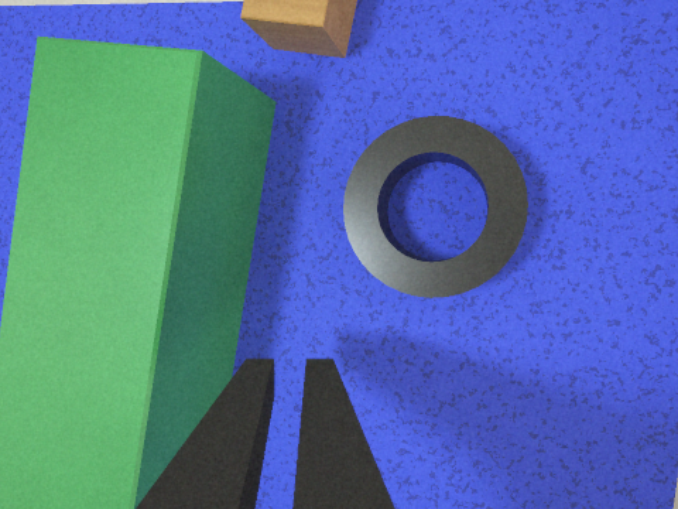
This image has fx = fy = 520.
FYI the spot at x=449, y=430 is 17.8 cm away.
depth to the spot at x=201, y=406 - 17.7 cm.
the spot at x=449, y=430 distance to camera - 17.8 cm.
